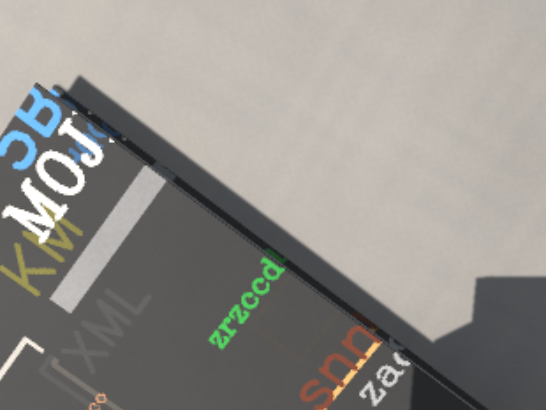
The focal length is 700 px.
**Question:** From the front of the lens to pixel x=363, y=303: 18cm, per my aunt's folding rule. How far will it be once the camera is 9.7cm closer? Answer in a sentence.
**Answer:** That comes to 8.3cm.

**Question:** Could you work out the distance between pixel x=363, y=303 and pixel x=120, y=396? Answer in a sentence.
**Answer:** It comes to 6.6cm.

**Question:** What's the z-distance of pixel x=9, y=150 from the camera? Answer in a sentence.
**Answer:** That's 16.7cm.

